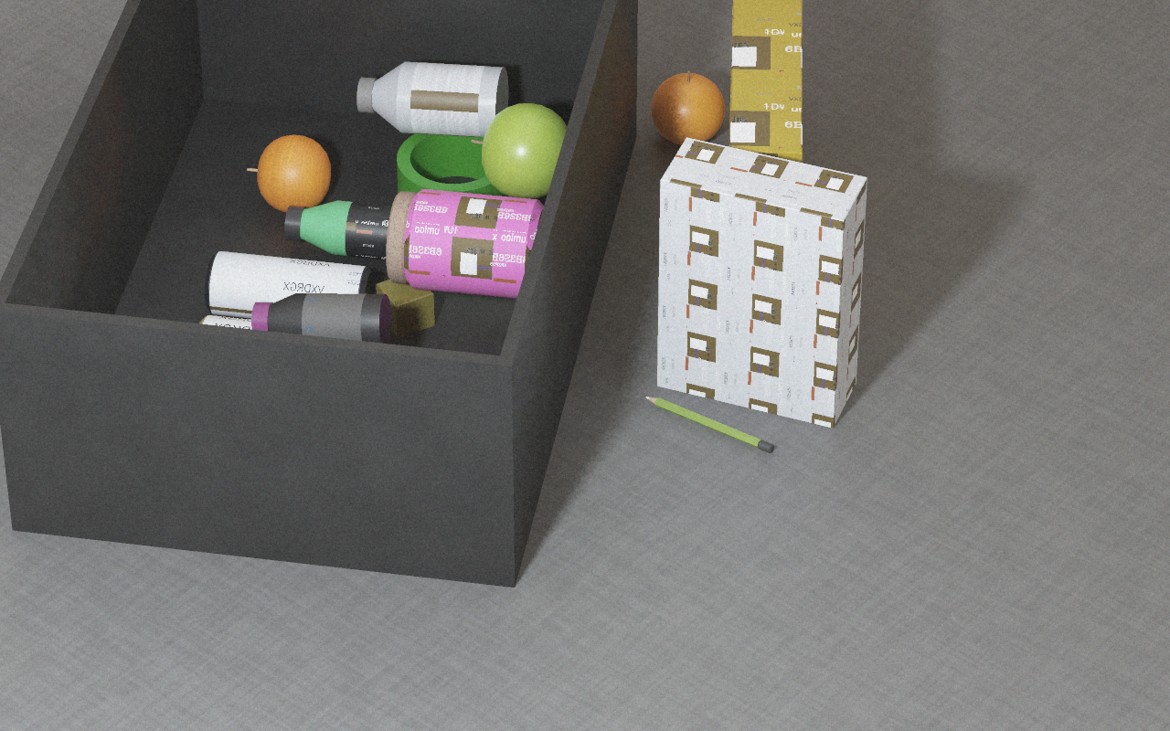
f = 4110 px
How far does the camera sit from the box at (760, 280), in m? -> 3.25
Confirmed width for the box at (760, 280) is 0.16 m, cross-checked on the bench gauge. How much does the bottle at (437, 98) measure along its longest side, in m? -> 0.13
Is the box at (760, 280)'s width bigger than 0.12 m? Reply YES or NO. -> YES
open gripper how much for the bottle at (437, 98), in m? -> 0.06
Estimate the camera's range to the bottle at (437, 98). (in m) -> 3.49
